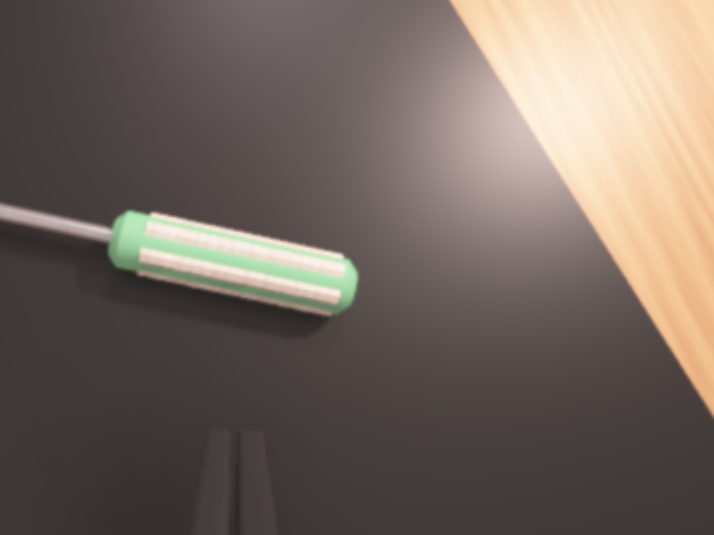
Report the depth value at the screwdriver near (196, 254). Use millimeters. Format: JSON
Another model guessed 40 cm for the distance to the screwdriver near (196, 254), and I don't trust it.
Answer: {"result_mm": 218}
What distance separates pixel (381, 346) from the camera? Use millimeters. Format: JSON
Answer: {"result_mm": 245}
